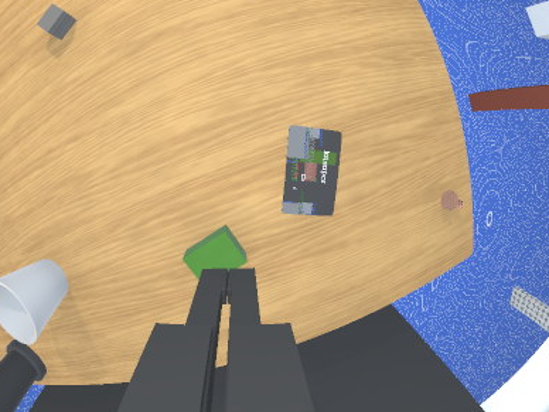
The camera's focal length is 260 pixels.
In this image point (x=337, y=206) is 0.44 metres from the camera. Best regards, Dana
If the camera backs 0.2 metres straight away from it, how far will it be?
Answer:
0.64 metres.
